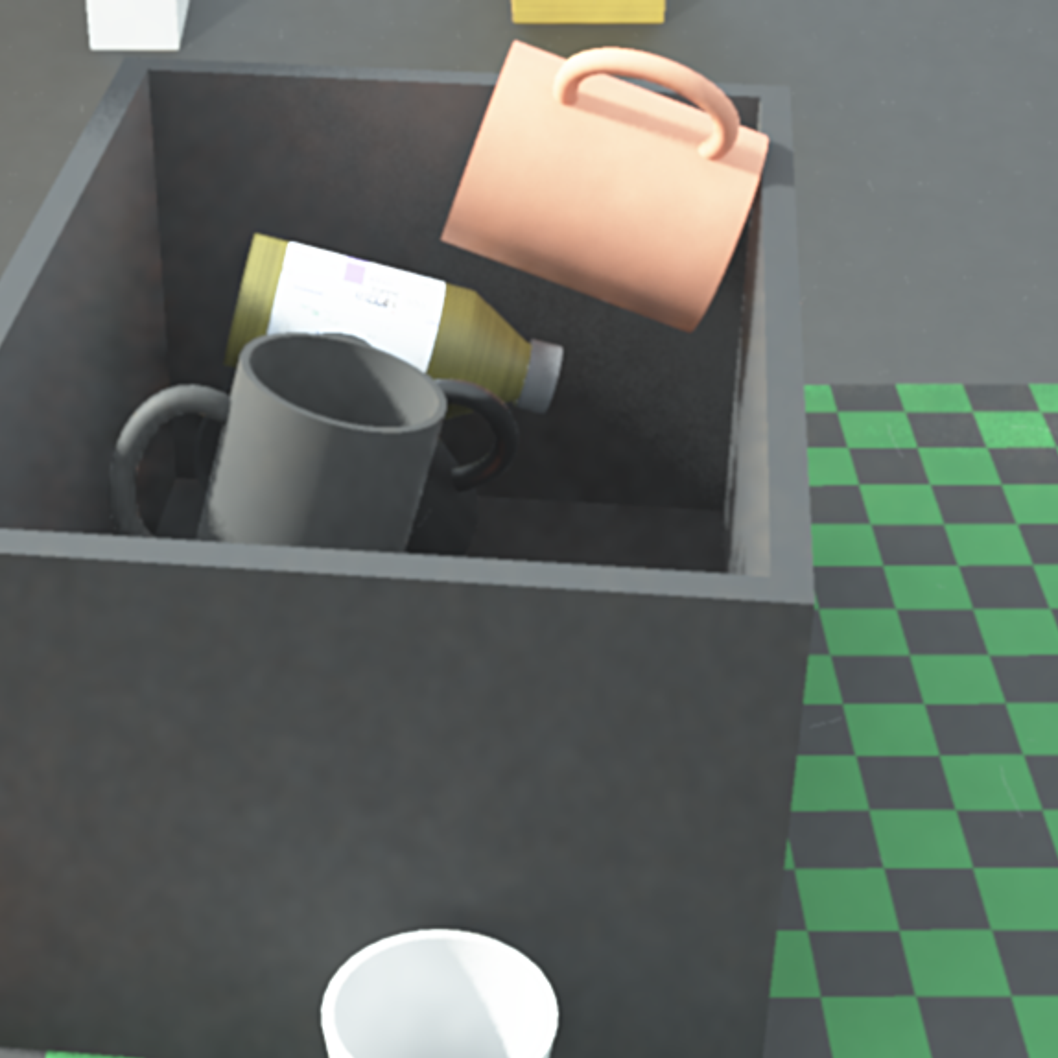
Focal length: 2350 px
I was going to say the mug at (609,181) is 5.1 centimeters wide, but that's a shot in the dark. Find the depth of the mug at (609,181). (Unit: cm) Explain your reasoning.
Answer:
Actual size: about 11.2 cm
Endpoints: (483, 123), (743, 221)
Apparent size = sqrt((743 - 483)^2 + (221 - 123)^2) = 278 px
Depth = focal length * actual size / apparent size = 2350 * 11.2 / 278 = 94.7 cm
